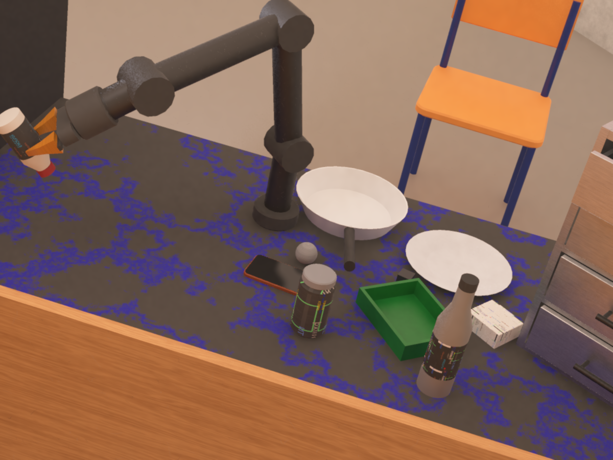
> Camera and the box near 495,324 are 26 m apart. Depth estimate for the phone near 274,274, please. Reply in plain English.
Roughly 1.83 m from the viewpoint.
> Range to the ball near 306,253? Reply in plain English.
It's about 1.86 m away.
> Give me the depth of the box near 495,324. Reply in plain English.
That 26 m doesn't fit this picture. I'd estimate 1.79 m.
